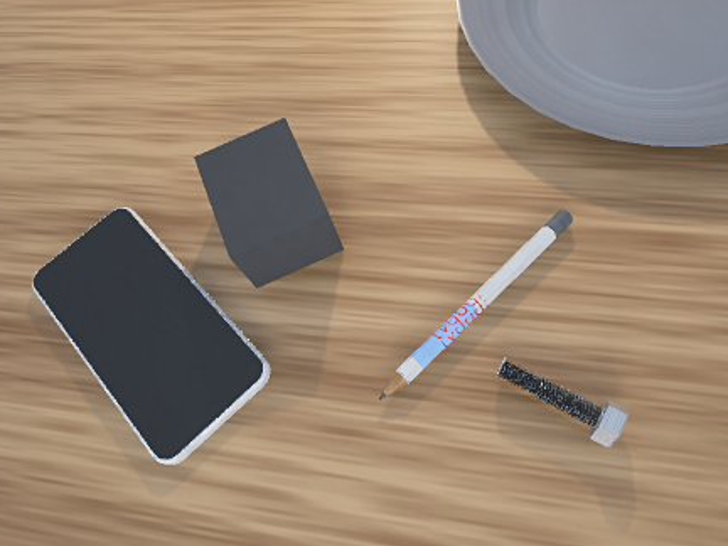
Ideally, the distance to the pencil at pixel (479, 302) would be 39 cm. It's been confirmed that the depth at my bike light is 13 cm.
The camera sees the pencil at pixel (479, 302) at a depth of 28.4 cm.
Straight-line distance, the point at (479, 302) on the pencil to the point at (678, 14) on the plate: 24.1 cm.
